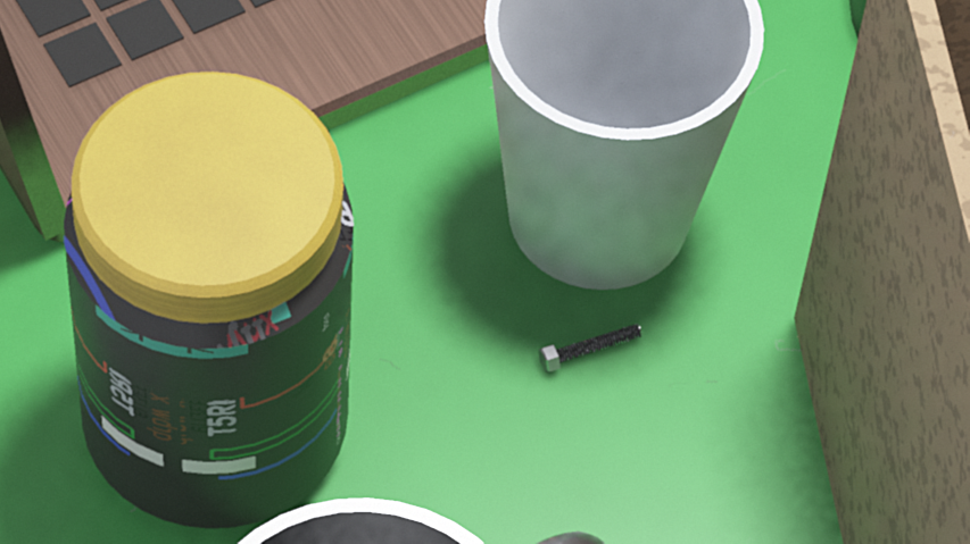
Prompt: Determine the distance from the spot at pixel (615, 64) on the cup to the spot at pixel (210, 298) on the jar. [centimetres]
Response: 17.6

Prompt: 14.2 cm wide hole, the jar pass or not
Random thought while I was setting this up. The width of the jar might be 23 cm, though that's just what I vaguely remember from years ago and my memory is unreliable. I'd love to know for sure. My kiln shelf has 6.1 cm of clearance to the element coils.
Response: Yep.

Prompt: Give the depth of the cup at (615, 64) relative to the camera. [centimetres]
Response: 91.4

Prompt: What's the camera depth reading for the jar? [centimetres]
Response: 78.4

